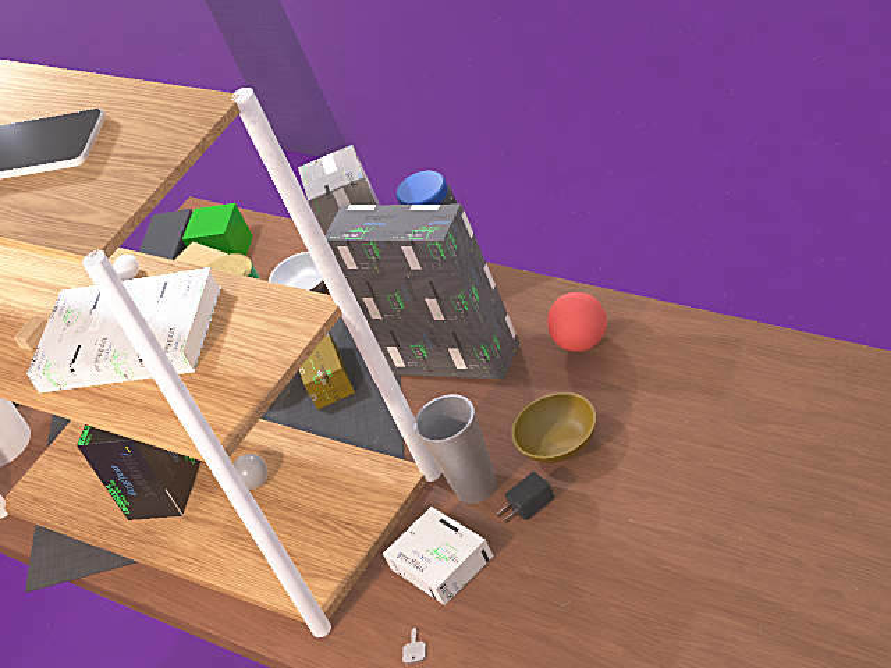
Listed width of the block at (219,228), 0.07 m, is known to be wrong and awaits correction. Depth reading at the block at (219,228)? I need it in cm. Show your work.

Real size ≈ 8.2 cm
Edges: (189, 221), (251, 232)
Size in pixels = √((251 − 189)² + (232 − 221)²) = 63 px
Focal length ≈ 1810 px
Distance = focal length × real size ÷ size in pixels = 1810 × 8.2 ÷ 63 = 235.6 cm
